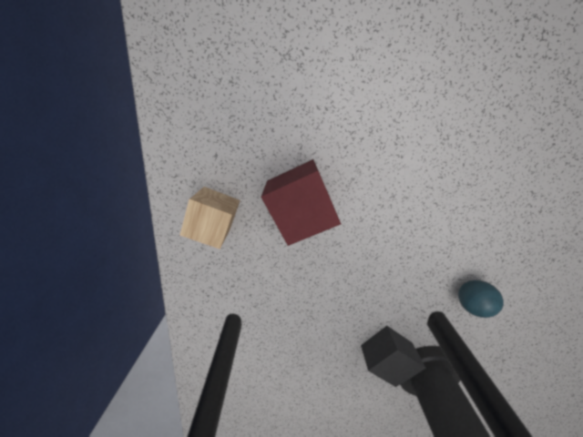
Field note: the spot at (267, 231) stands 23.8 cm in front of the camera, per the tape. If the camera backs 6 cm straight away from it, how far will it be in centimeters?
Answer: That comes to 29.8 cm.
